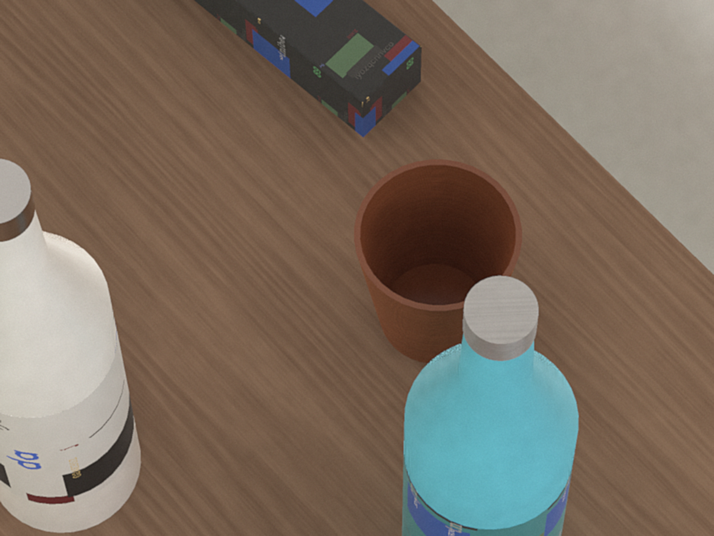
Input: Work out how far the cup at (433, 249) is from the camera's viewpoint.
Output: Maybe 1.51 m.
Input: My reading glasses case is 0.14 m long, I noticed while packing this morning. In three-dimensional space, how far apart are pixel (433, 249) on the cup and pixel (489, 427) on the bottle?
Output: I get 0.28 m.
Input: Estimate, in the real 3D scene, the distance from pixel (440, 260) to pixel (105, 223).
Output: Roughly 0.18 m.
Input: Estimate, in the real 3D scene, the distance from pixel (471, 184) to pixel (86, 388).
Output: 0.24 m
